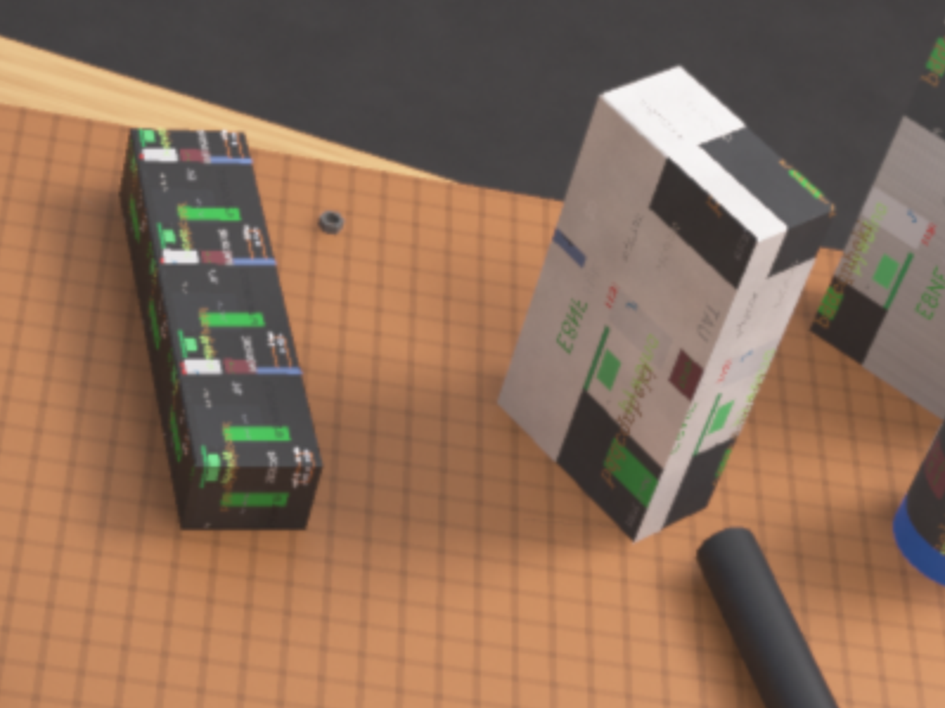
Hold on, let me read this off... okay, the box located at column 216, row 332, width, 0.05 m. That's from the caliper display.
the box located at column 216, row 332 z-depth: 0.92 m
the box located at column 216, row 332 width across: 0.05 m
